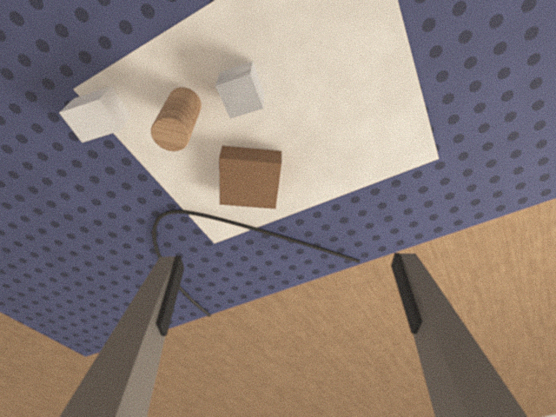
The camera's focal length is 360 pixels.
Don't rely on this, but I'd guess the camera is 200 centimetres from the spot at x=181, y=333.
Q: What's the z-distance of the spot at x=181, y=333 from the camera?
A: roughly 253 centimetres
